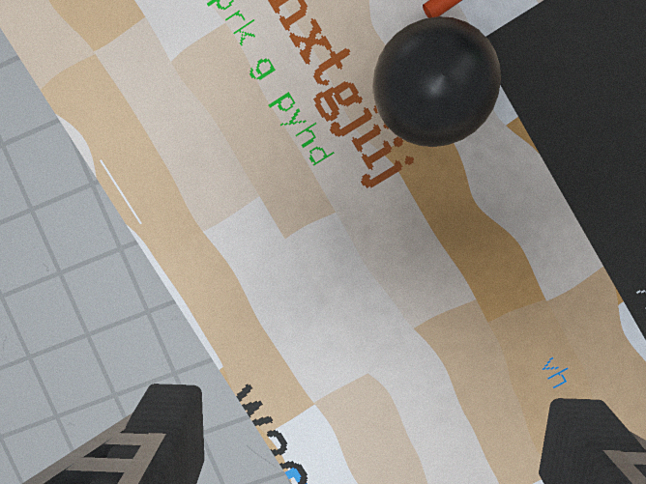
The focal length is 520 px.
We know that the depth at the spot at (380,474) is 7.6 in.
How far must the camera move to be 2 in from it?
5.6 in

